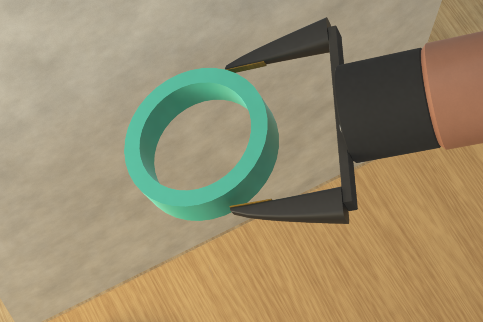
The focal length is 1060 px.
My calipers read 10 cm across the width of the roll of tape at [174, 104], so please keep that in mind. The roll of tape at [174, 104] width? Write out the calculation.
Physical size = 10.0 cm (your figure)
So the width is 10.0 cm.
